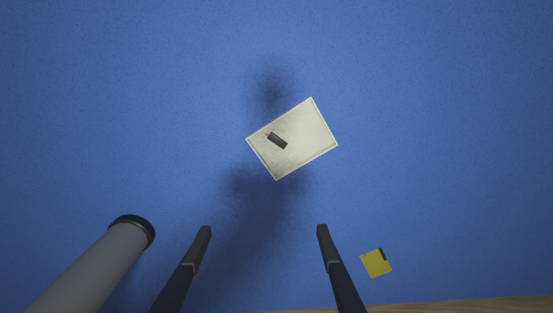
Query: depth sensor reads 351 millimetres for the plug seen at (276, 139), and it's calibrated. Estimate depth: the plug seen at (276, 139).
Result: 351 millimetres
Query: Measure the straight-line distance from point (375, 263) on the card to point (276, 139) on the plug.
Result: About 384 millimetres
